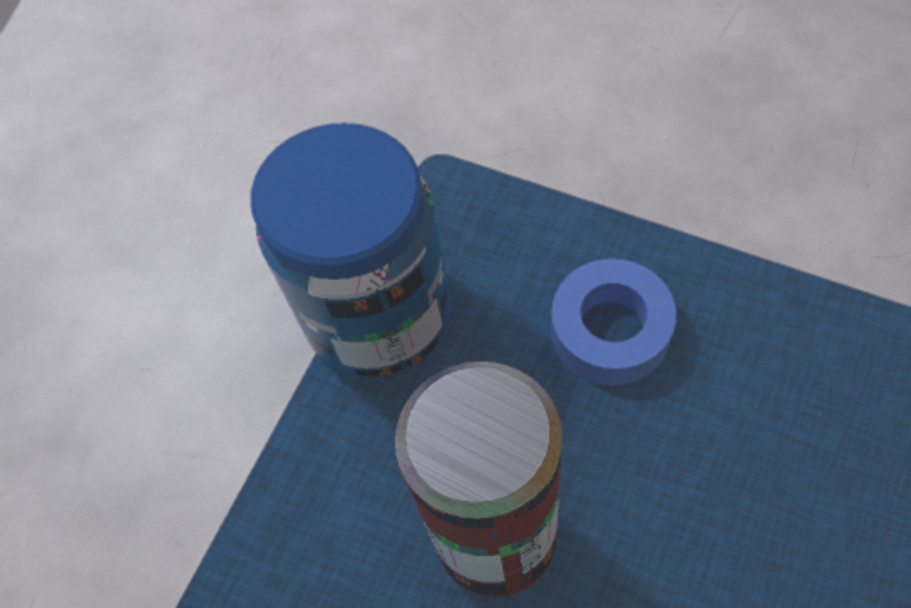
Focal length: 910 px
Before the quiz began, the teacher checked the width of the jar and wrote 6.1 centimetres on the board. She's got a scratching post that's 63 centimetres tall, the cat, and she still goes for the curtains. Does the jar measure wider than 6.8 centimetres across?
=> no
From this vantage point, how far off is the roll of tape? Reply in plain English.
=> Seen from the camera, the roll of tape lies at a depth of 38.9 centimetres.
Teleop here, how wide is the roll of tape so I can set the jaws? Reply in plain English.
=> The true width of the roll of tape is 5.1 centimetres.
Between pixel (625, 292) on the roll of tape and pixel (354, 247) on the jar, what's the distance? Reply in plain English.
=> The distance from pixel (625, 292) on the roll of tape to pixel (354, 247) on the jar is 13 centimetres.
